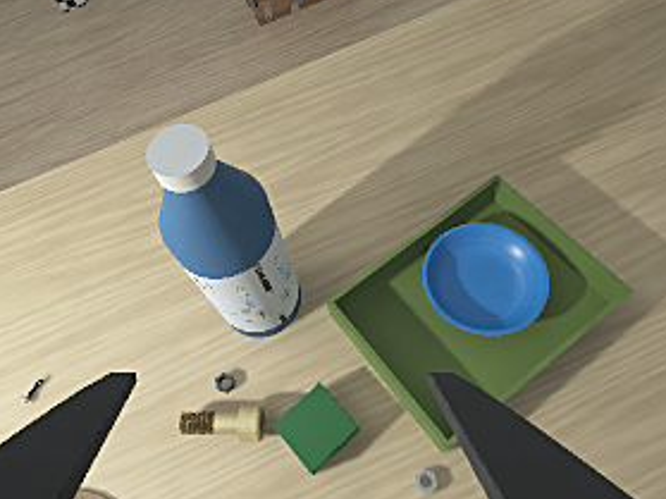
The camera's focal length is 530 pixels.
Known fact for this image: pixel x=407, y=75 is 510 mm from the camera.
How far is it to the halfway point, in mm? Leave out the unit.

255

